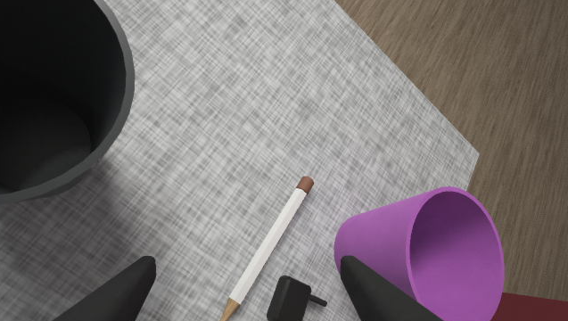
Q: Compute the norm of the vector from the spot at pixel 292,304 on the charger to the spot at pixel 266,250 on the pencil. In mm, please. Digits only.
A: 41
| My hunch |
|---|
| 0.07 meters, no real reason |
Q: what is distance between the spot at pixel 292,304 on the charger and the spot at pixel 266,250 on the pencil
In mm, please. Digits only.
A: 41
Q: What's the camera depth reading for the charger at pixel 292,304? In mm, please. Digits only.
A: 232
